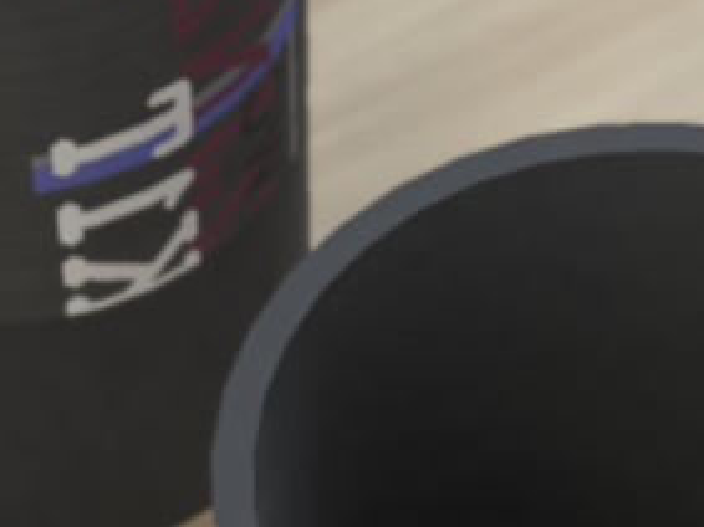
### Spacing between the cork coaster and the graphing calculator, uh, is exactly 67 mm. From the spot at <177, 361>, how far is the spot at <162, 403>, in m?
~0.006 m

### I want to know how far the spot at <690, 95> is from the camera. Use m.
~0.406 m

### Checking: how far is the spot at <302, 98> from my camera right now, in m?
~0.345 m

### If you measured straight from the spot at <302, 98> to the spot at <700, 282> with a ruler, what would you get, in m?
~0.068 m

